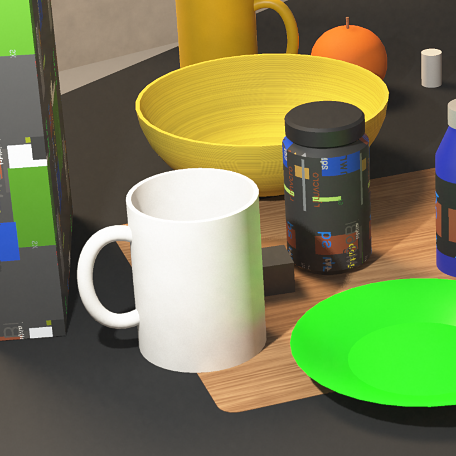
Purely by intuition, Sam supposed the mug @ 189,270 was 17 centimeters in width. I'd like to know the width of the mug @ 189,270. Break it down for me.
Distance ≈ 115.2 cm
Opposite edges: (77, 276), (262, 266)
Apparent span = sqrt((262 - 77)^2 + (276 - 266)^2) = 185 px
Focal length ≈ 1790 px
Actual span = distance * apparent span / focal length = 115.2 * 185 / 1790 = 11.9 cm
